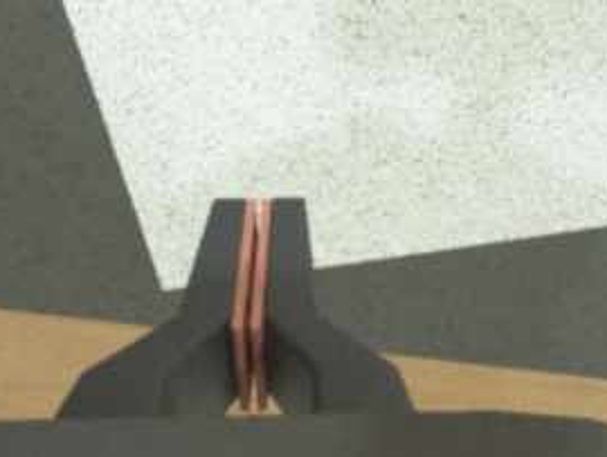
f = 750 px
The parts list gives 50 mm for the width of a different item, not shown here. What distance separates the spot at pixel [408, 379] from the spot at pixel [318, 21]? About 1448 mm, straight-line.
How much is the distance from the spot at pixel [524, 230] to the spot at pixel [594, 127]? They're about 70 mm apart.
